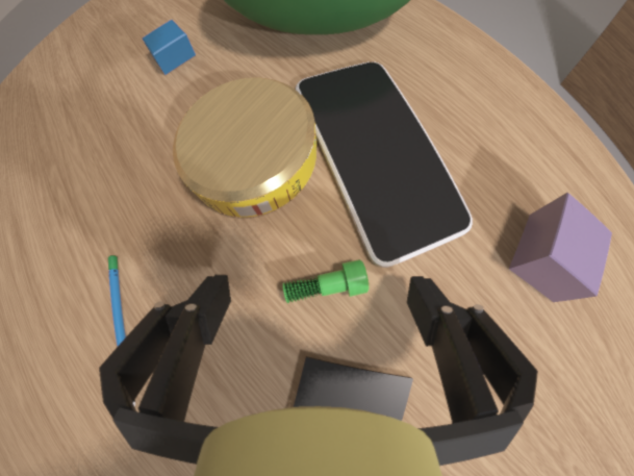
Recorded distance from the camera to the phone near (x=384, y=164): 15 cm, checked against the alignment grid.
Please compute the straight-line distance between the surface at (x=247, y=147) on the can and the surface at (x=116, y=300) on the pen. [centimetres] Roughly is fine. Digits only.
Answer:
10
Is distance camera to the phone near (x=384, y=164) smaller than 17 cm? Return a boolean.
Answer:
true
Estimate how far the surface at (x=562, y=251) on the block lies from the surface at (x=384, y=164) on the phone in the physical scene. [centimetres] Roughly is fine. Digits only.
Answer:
10
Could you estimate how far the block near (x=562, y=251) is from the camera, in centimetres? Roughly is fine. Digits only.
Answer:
11
